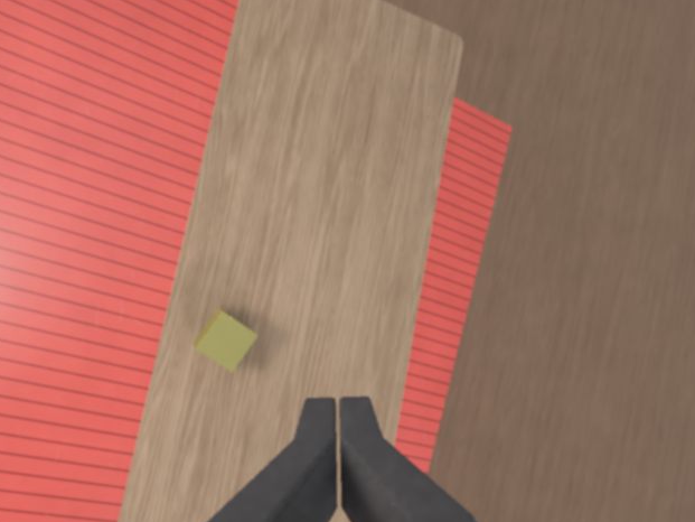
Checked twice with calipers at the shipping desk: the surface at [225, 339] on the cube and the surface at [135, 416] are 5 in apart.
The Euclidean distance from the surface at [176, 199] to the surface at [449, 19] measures 62 in.
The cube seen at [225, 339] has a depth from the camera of 19 in.
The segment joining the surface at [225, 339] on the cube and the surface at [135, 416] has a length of 5 in.
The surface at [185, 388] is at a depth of 20 in.
